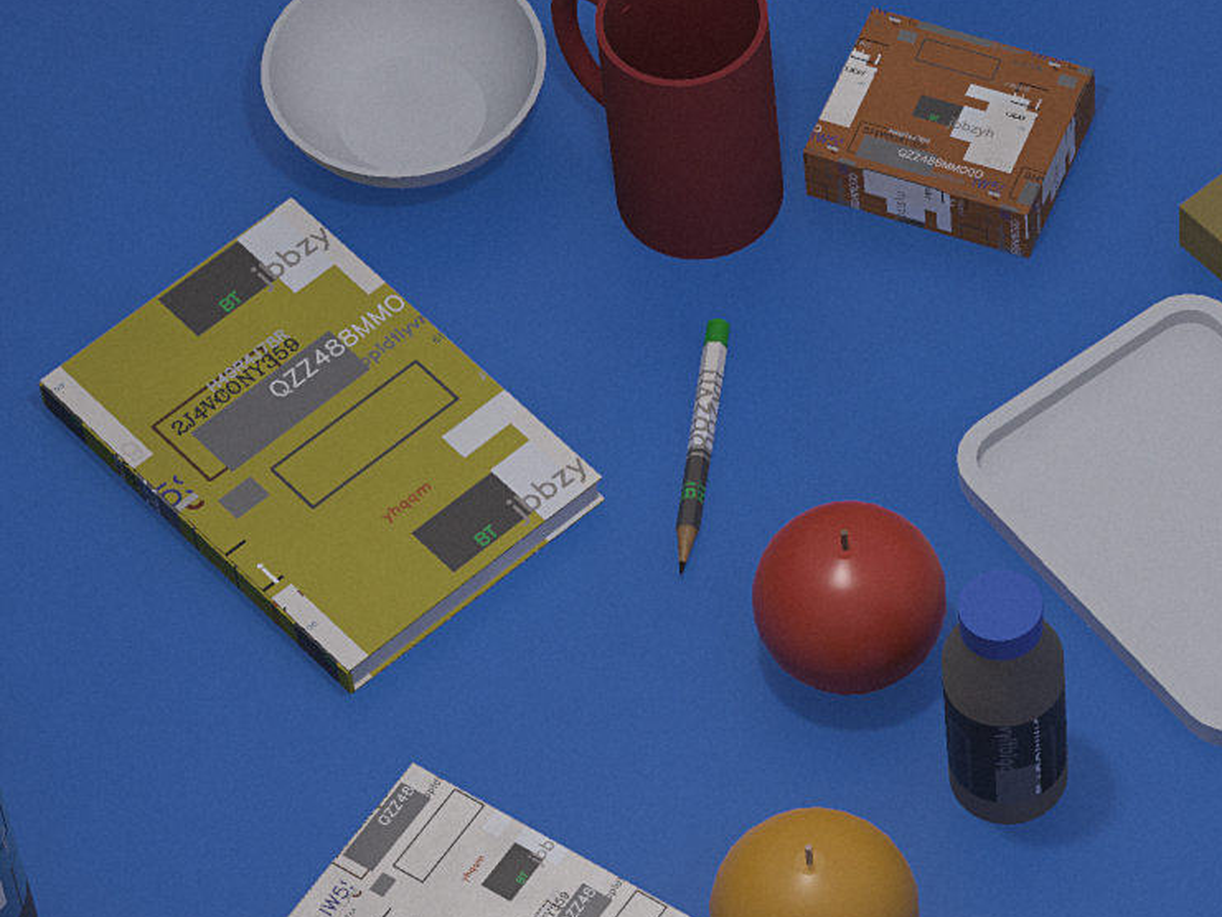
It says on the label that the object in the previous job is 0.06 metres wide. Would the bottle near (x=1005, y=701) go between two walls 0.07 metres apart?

yes

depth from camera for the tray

2.55 metres

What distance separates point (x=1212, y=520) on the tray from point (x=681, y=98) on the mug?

0.25 metres

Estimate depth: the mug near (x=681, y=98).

2.55 metres

